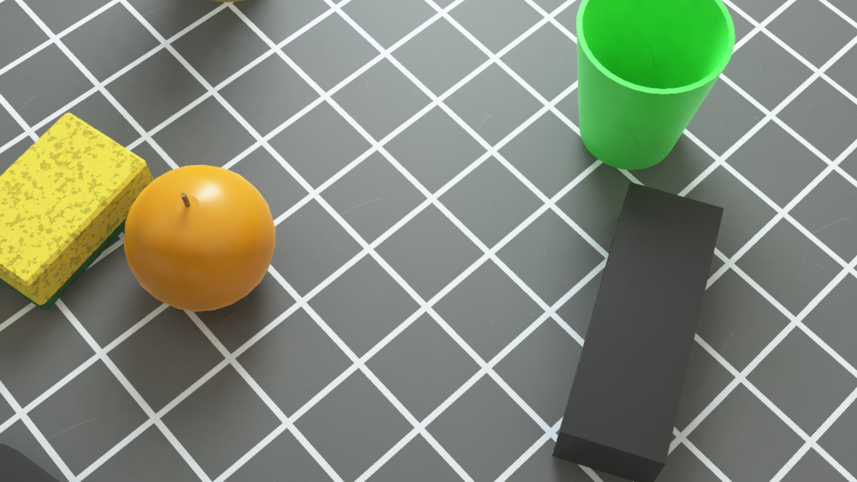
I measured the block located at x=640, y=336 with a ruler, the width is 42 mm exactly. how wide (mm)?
42 mm

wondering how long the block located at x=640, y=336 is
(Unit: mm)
~121 mm

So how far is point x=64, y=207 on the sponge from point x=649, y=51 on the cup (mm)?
~272 mm

